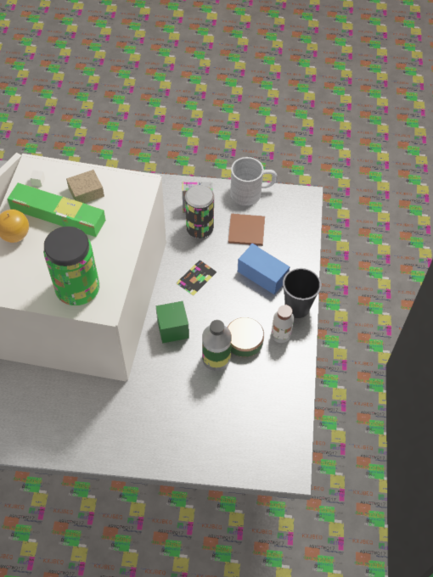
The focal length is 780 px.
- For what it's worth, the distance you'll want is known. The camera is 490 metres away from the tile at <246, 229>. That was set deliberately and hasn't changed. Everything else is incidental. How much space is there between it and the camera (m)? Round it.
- I think there's been a mix-up: it looks like 1.9 metres, not 490 metres.
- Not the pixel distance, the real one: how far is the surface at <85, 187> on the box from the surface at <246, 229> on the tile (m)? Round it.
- The distance is about 0.4 metres.
